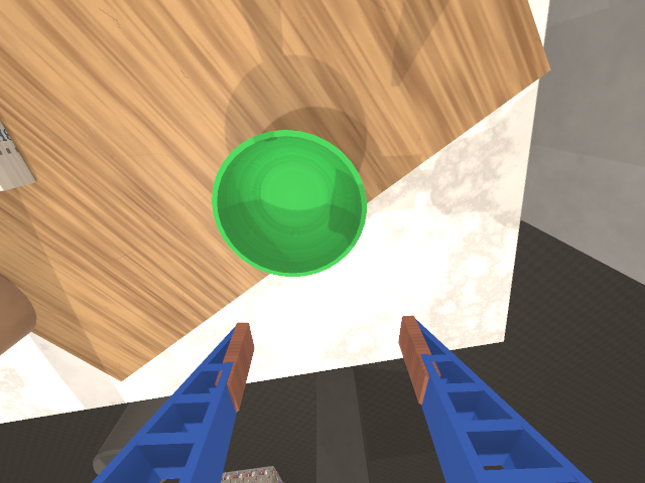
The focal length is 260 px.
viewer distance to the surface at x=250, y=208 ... 18.3 centimeters
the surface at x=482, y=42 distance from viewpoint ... 15.3 centimeters
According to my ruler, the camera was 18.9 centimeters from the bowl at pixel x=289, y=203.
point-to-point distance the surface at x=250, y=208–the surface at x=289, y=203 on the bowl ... 2.8 centimeters
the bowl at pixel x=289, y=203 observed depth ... 18.9 centimeters
